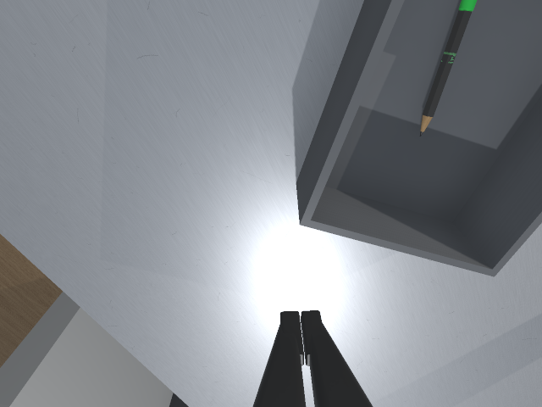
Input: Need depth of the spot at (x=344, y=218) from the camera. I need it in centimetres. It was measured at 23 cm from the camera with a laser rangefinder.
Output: 23 cm
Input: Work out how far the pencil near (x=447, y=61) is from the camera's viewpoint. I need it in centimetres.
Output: about 21.2 cm
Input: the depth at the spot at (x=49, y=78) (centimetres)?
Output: about 23.6 cm
